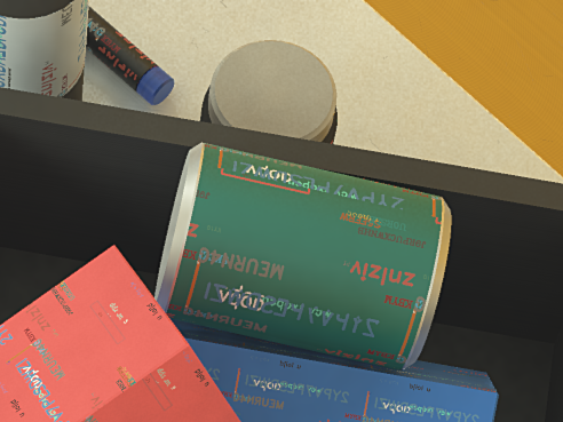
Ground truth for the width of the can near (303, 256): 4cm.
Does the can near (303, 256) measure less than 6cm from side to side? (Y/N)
Y
